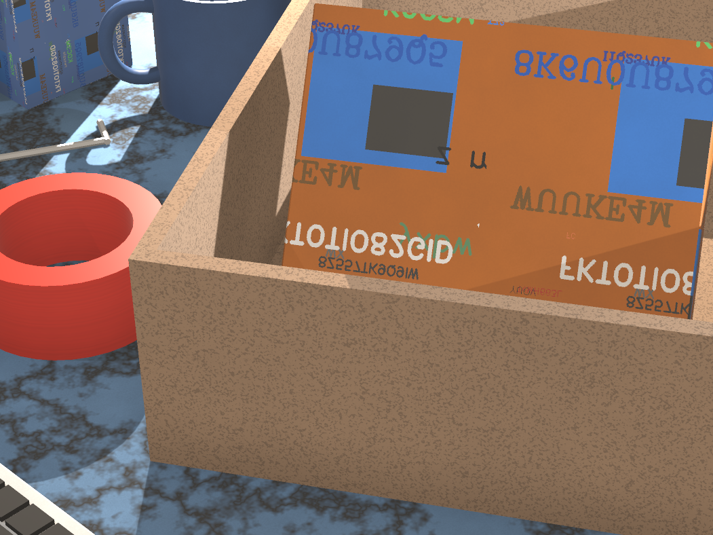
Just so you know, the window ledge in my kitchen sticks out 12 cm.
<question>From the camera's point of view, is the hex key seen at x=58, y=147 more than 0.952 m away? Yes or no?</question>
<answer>Yes.</answer>
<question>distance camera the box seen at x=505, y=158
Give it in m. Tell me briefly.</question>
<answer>The box seen at x=505, y=158 sits 0.874 m from the camera.</answer>
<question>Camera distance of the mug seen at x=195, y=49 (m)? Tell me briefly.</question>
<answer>The camera sees the mug seen at x=195, y=49 at a depth of 1.121 m.</answer>
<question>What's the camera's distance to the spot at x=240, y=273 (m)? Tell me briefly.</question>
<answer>The distance between the lens and the spot at x=240, y=273 is 0.804 m.</answer>
